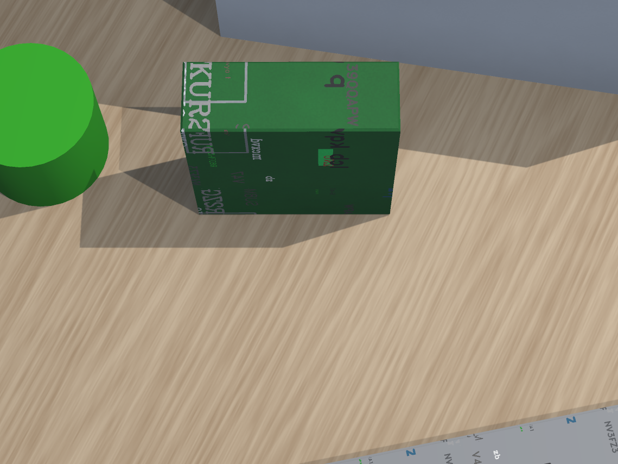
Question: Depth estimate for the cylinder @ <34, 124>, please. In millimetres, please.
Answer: 510 mm

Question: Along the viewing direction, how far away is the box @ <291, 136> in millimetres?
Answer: 469 mm

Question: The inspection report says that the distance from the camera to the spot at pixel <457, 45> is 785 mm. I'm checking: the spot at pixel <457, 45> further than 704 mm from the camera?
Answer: yes

